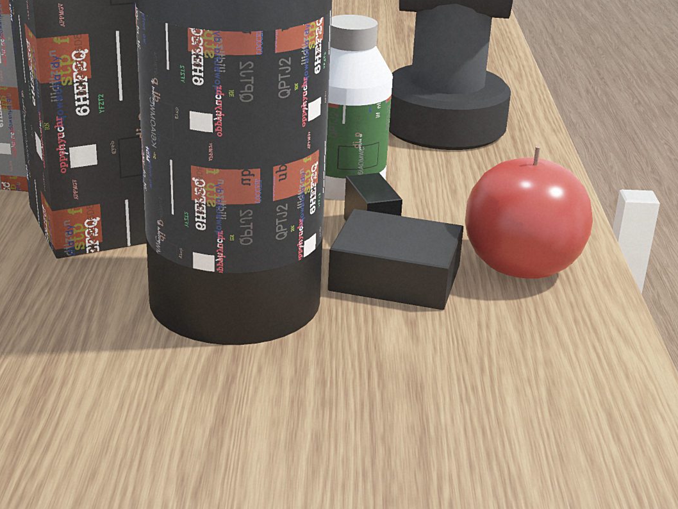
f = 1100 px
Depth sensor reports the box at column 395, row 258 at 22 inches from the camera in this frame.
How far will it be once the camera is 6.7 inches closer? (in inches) That would be 15.3 inches.
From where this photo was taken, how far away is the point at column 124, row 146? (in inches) That's 22.9 inches.
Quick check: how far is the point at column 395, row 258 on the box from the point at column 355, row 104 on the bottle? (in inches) It comes to 5 inches.
